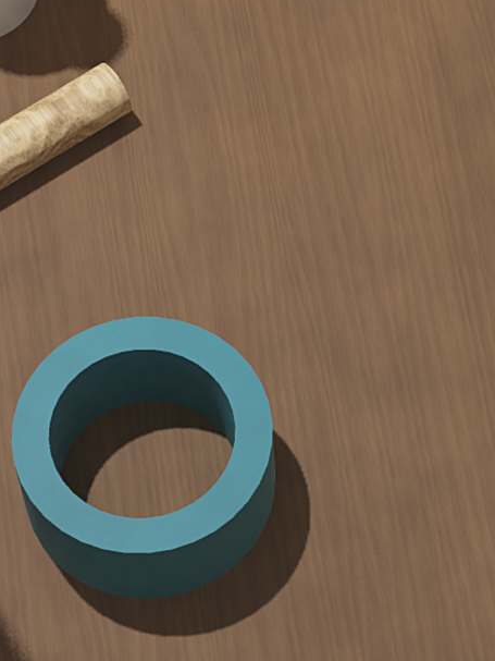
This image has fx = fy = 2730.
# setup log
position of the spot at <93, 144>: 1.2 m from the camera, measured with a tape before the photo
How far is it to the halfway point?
0.6 m

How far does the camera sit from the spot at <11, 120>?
1.18 m

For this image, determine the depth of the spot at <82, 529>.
1.064 m

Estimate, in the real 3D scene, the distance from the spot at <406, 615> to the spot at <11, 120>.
0.277 m

